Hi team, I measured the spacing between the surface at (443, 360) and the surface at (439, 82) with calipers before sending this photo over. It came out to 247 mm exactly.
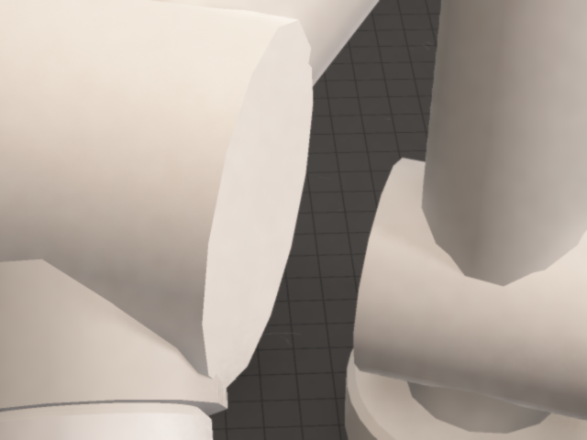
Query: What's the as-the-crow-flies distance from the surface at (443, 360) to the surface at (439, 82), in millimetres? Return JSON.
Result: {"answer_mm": 247}
